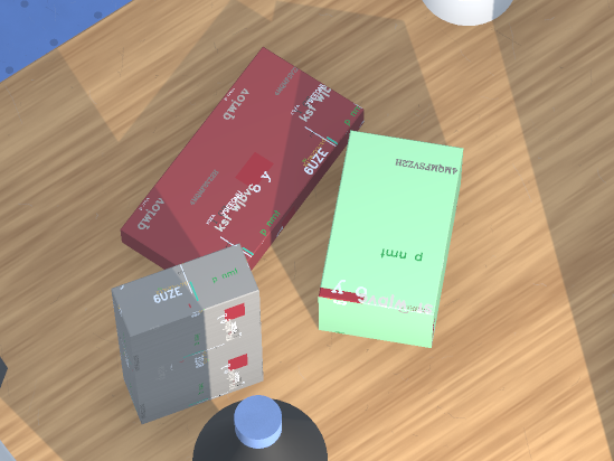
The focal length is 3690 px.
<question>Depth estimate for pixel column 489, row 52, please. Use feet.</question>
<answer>About 9.1 ft.</answer>
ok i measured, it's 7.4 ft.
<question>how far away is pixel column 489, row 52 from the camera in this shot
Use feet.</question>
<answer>7.4 ft.</answer>
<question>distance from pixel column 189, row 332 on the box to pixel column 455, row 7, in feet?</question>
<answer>About 1 ft.</answer>
